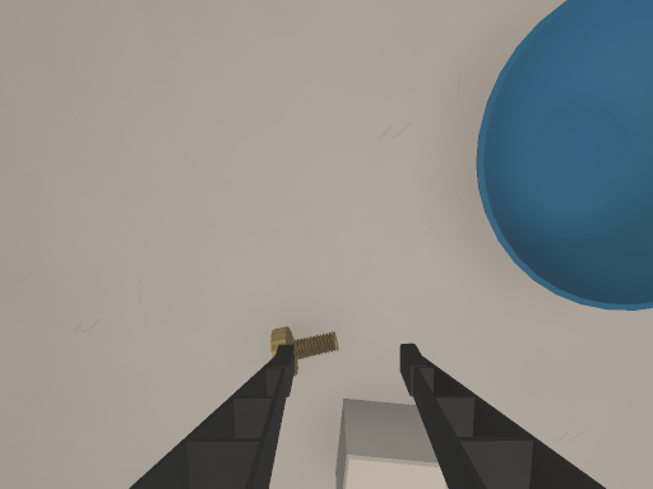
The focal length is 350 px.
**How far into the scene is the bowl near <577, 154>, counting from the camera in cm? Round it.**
Along the camera's viewing axis, the bowl near <577, 154> is 20 centimetres out.

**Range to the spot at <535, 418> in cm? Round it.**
The z-distance from the camera to the spot at <535, 418> is 23 centimetres.

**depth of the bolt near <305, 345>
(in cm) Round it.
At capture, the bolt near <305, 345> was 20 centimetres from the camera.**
The z-distance from the camera to the bolt near <305, 345> is 20 centimetres.

